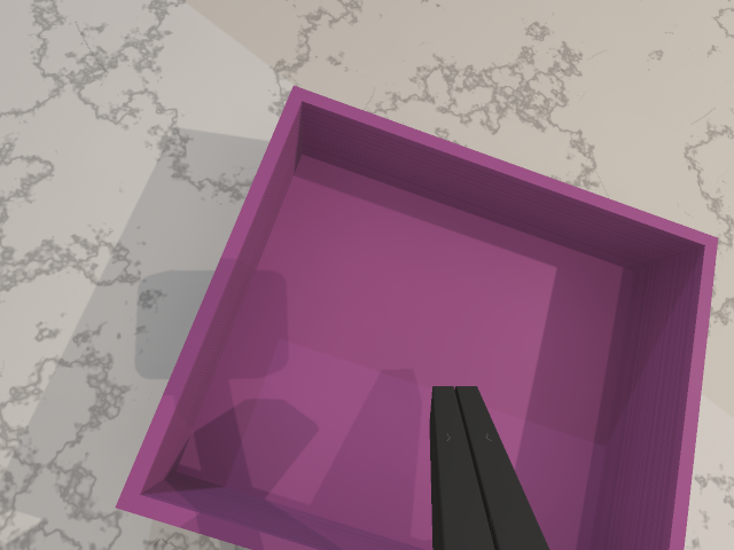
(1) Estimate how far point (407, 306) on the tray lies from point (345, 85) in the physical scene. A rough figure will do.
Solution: 11 cm
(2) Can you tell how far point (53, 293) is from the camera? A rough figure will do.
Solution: 18 cm
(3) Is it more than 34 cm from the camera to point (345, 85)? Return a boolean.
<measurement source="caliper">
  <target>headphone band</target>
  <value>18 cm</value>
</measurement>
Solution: false
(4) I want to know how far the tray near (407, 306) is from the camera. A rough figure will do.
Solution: 19 cm
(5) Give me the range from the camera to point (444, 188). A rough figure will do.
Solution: 19 cm
